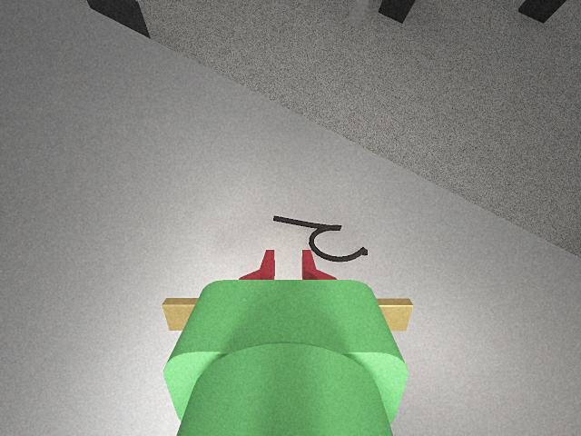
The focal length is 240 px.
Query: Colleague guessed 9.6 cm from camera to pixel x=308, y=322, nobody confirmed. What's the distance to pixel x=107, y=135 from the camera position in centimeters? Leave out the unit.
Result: 31.4
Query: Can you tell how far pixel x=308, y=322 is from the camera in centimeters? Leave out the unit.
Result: 9.5
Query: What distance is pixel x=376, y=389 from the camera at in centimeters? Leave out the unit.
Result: 8
